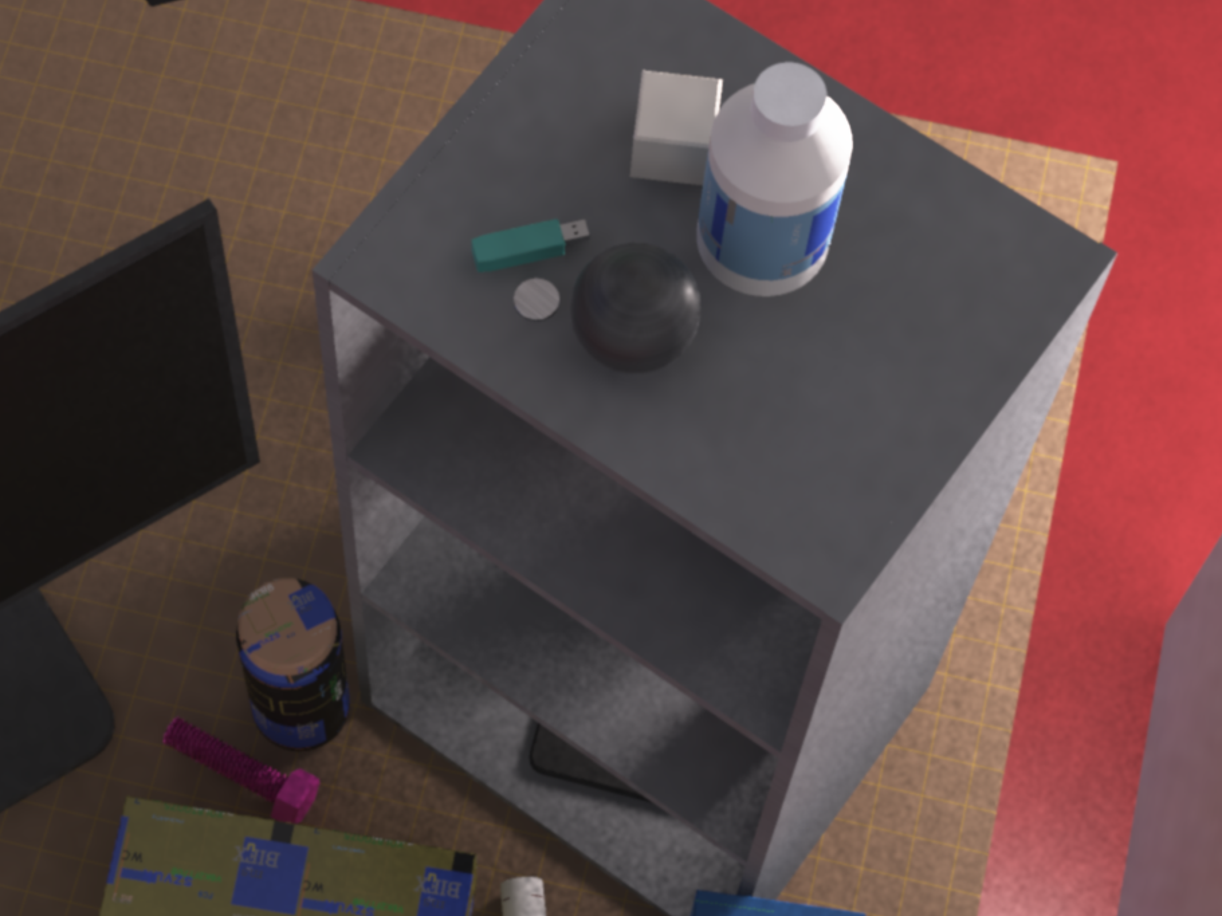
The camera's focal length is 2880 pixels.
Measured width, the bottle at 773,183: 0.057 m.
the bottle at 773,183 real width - 0.057 m
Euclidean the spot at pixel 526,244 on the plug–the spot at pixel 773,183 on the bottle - 0.129 m
